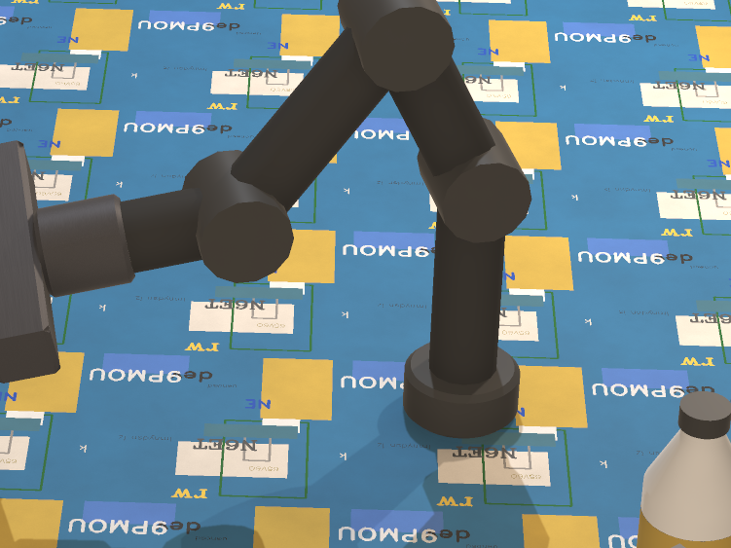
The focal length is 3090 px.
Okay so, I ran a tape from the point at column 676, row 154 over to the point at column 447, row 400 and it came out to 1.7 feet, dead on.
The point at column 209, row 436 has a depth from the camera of 8 feet.
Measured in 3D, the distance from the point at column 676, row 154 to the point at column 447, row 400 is 1.7 feet.
